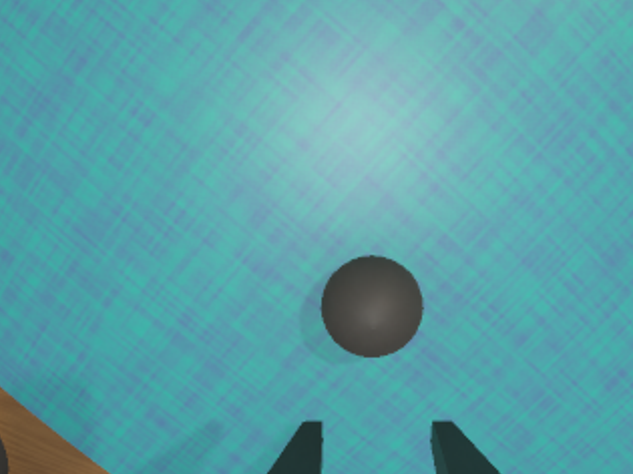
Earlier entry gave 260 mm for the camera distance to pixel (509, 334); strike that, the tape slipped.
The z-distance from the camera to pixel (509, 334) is 282 mm.
